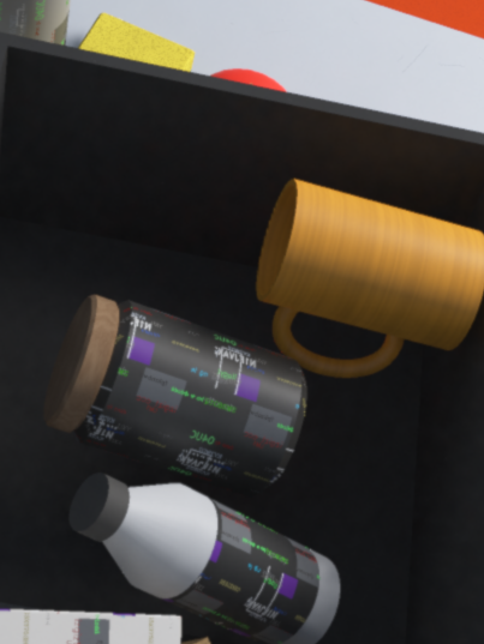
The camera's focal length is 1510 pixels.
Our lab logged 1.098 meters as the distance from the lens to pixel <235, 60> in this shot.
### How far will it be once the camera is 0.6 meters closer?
0.498 meters

